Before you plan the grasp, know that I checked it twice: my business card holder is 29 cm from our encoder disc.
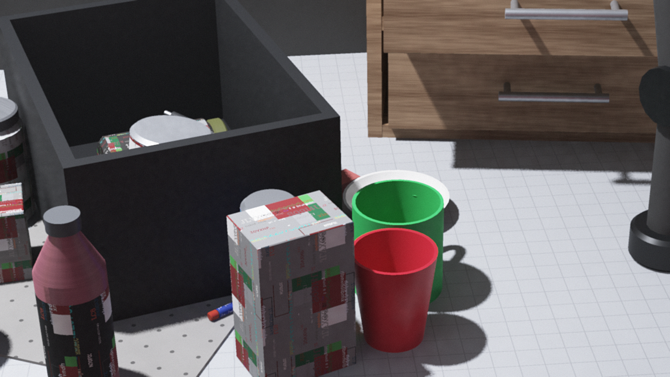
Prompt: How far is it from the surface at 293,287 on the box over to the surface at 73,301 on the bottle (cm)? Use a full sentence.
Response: Taking depth into account, the surface at 293,287 on the box and the surface at 73,301 on the bottle are 18.3 cm apart.

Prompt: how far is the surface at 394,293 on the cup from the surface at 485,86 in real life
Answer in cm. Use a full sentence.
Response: The straight-line distance between the surface at 394,293 on the cup and the surface at 485,86 is 43.2 cm.

